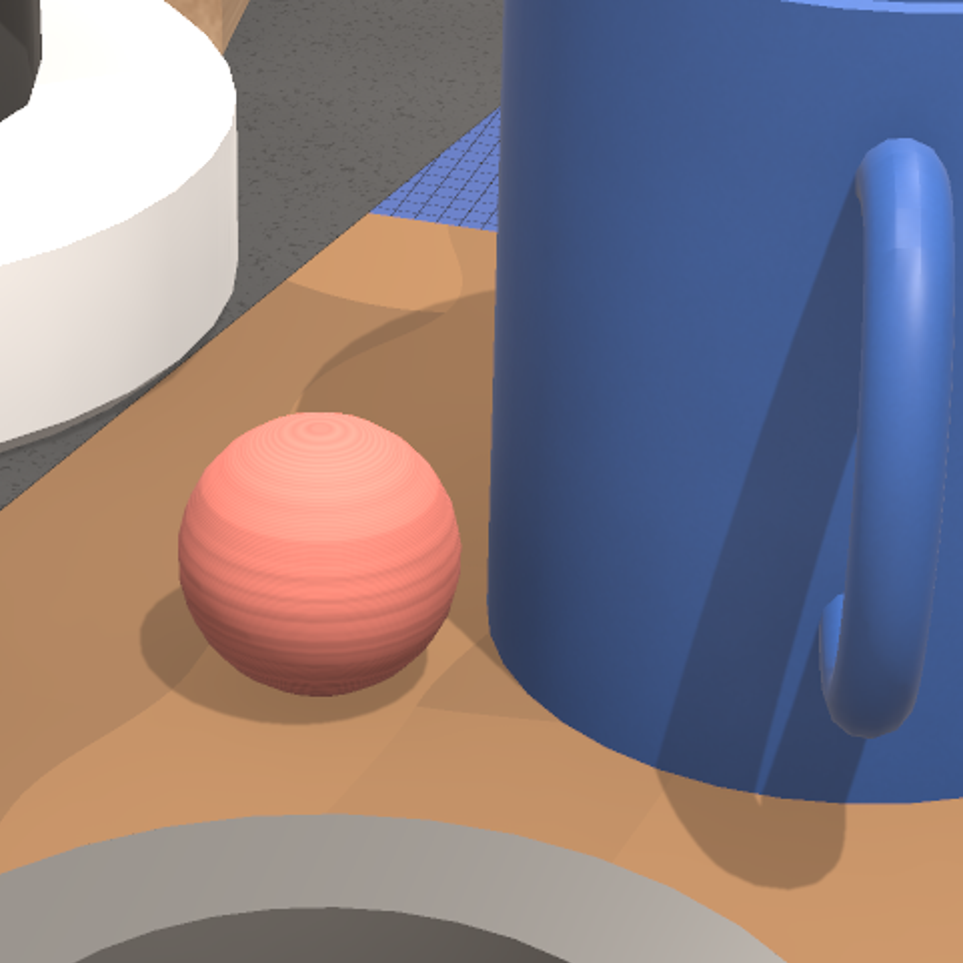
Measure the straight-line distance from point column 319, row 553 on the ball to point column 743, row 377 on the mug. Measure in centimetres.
5.8 cm.

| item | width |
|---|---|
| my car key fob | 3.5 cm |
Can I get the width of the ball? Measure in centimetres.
3.5 cm.

